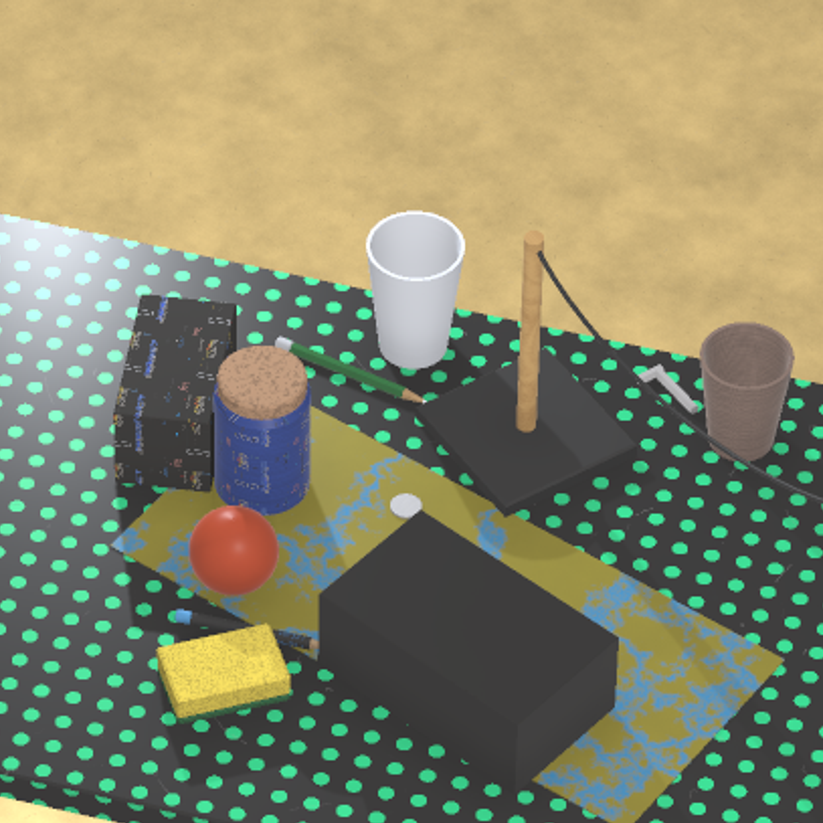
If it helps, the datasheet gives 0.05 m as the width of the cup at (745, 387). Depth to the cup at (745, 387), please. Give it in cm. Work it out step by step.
True span = 5.0 cm (as stated)
Edges: (703, 379), (783, 399)
Span in the image = sqrt((783 - 703)**2 + (399 - 379)**2) = 82 px
Focal length ~ 6720 px
Depth = focal length * true span / span in the image = 6720 * 5.0 / 82 = 409.8 cm
